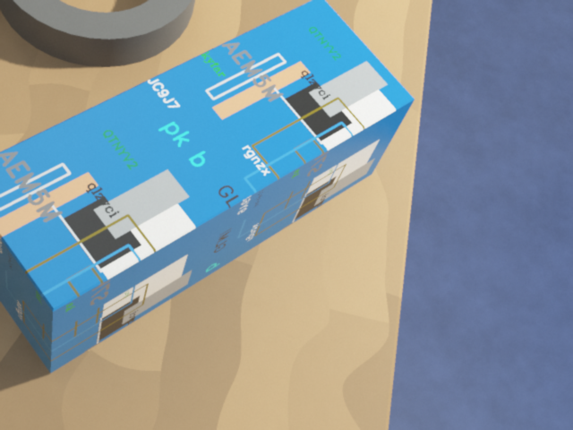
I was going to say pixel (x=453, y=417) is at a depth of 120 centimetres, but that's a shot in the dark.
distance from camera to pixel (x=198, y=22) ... 55.6 centimetres.
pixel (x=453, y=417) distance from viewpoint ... 150 centimetres.
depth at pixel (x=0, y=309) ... 44.9 centimetres.
